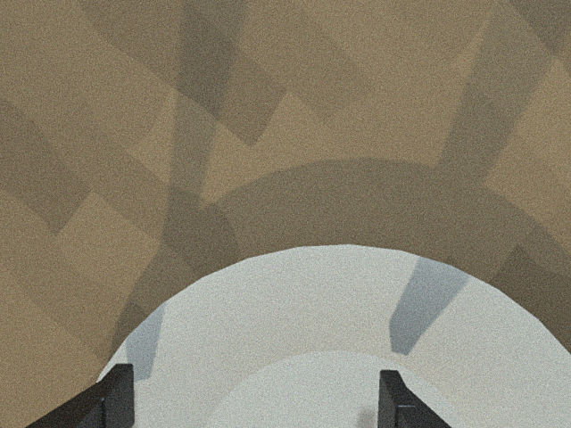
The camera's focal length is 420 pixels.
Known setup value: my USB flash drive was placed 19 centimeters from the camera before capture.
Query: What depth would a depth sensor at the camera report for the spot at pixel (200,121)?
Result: 14 centimeters
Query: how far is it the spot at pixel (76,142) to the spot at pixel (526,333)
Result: 15.7 centimeters
